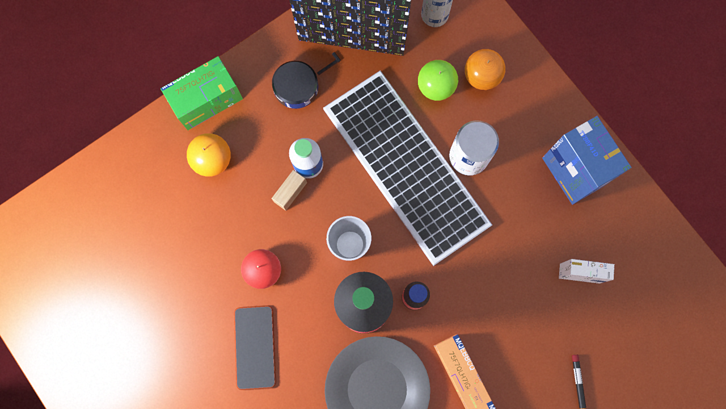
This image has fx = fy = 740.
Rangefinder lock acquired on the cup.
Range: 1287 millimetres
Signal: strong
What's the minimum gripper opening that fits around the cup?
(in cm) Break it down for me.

Depth = 128.7 cm (your figure)
Endpoints: (326, 238), (371, 238)
Size in the image = 371 - 326 = 45 px
Actual size = depth * size in the image / focal length = 128.7 * 45 / 740 = 7.8 cm
